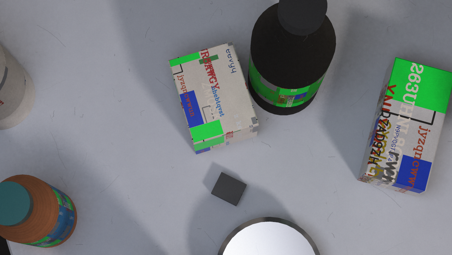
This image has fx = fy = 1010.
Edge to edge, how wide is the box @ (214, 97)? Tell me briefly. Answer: 53 mm wide.
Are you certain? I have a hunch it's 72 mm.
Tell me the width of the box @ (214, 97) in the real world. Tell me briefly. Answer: Maybe 53 mm.
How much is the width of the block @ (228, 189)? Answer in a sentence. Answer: I'd estimate 23 mm.
